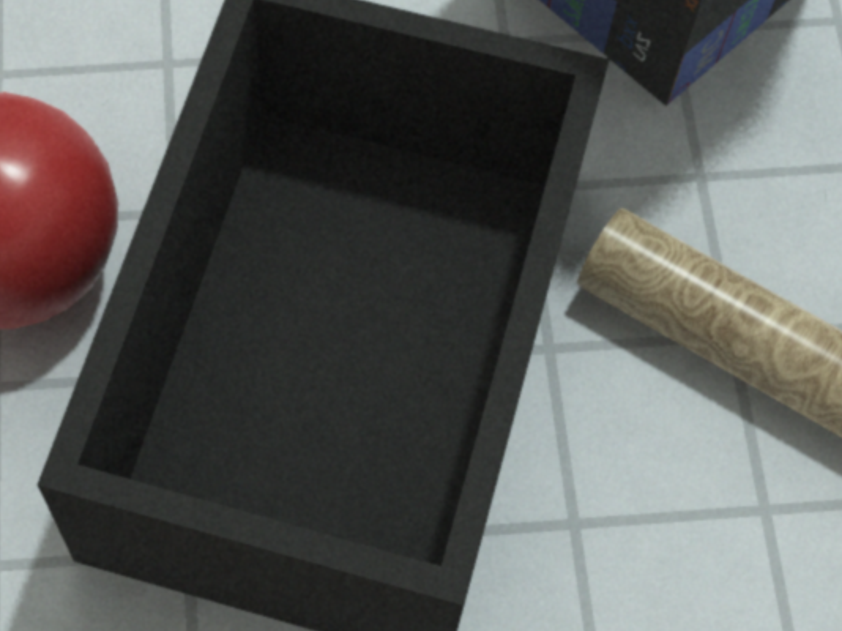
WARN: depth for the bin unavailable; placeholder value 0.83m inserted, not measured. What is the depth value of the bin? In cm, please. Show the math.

True span ≈ 16.4 cm
Edges: (234, 607), (393, 8)
Span in pixels = √((393 - 234)² + (607 - 8)²) = 620 px
Focal length ≈ 1650 px
Distance from the camera = focal length × true span / span in pixels = 1650 × 16.4 / 620 = 43.6 cm
